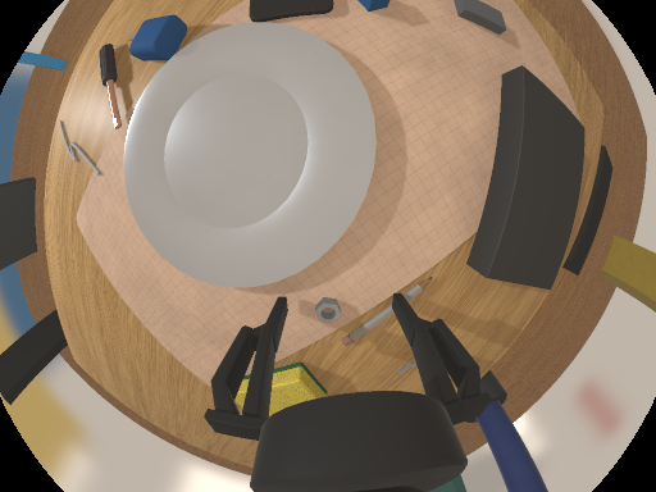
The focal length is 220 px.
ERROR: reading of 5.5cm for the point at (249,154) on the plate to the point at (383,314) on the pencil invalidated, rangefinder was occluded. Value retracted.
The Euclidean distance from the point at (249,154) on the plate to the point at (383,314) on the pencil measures 17.3cm.
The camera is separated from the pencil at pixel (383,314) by 19cm.
